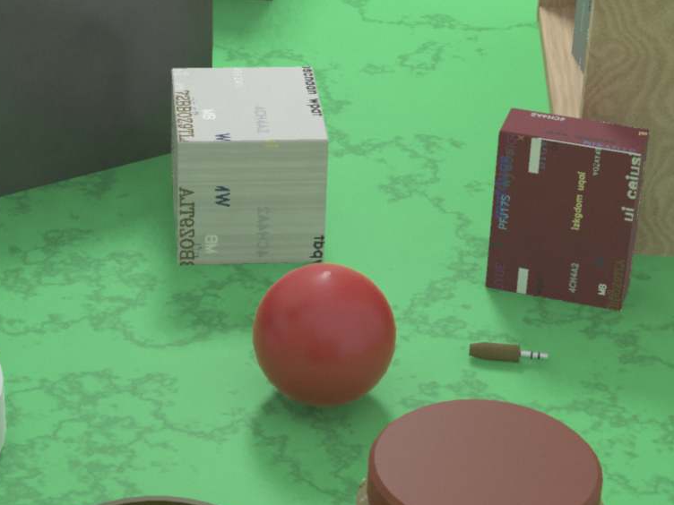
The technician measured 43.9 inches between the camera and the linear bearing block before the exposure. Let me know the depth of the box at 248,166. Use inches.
40.9 inches.
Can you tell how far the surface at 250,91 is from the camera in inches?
42.5 inches.
